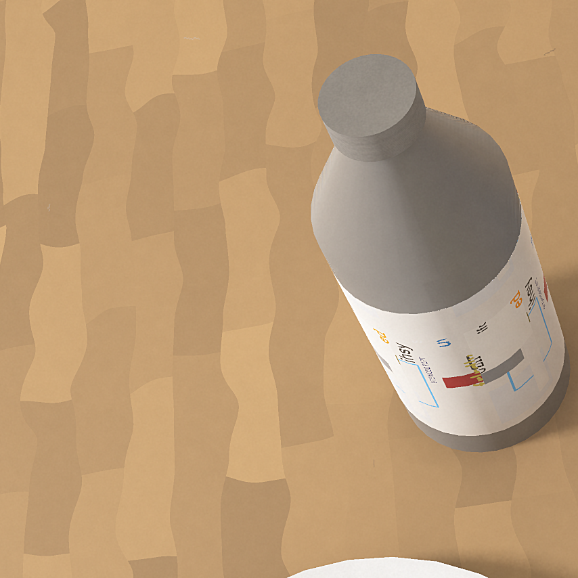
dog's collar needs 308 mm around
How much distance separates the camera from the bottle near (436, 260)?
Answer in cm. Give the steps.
Physical size ~ 6.4 cm
Endpoints: (339, 283), (526, 221)
Size in the image = sqrt((526 - 339)**2 + (283 - 221)**2) = 197 px
Focal length ~ 1610 px
Depth = focal length * physical size / size in the image = 1610 * 6.4 / 197 = 52.3 cm
